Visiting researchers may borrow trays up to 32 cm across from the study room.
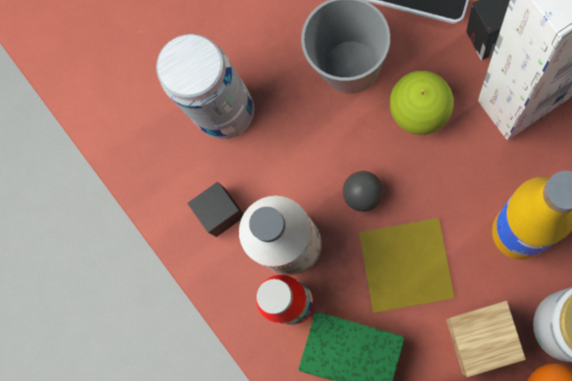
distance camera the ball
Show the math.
Physical size: about 4.1 cm
Edges: (342, 191), (383, 191)
Apparent size = 383 - 342 = 41 px
Focal length: about 770 px
Depth = focal length * physical size / apparent size = 770 * 4.1 / 41 = 77.0 cm
